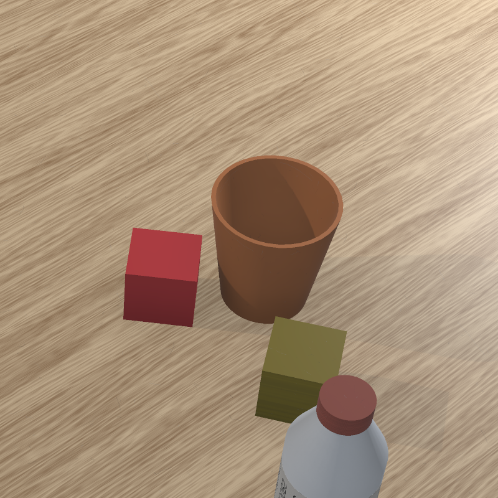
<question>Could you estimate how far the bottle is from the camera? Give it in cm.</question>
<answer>Depth: 75.5 cm.</answer>
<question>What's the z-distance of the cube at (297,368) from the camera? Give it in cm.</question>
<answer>Its depth is about 89 cm.</answer>
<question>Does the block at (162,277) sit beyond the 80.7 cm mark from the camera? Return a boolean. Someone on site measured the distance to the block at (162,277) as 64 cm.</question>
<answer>False.</answer>
